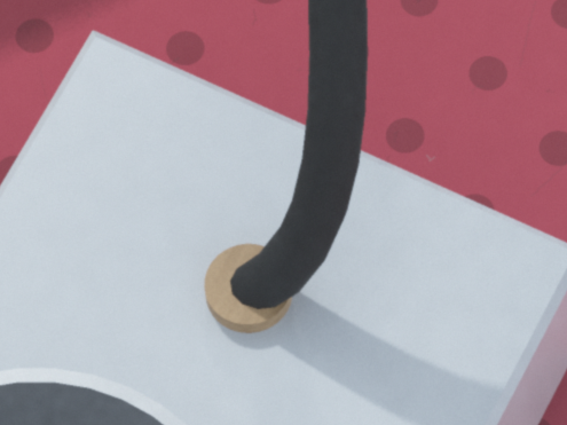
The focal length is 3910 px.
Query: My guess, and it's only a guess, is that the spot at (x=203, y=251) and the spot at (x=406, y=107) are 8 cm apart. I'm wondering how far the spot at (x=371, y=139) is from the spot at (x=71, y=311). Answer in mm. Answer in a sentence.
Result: They're about 112 millimeters apart.
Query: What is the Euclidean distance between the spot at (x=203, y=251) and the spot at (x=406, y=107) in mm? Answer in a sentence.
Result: The distance is about 98 millimeters.
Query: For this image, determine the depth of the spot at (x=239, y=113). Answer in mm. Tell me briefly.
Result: Somewhere near 874 millimeters.
